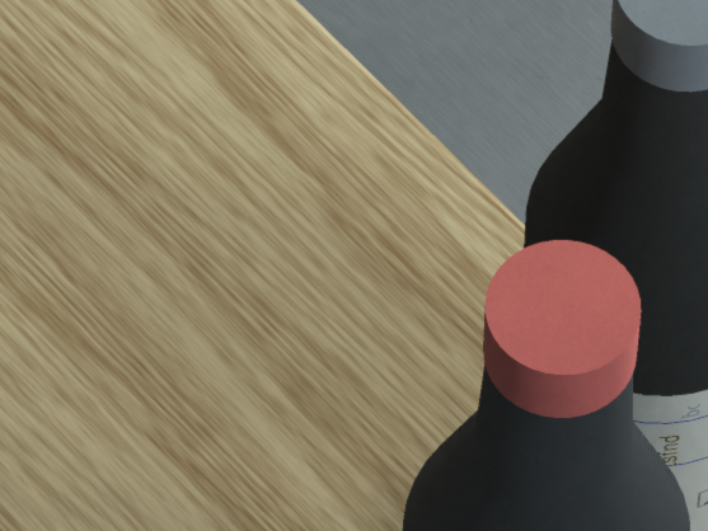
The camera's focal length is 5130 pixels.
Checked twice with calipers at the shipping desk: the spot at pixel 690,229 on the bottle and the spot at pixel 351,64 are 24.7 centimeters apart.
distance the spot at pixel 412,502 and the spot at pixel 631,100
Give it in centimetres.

10.1

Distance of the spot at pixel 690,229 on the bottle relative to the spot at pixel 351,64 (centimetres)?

24.7

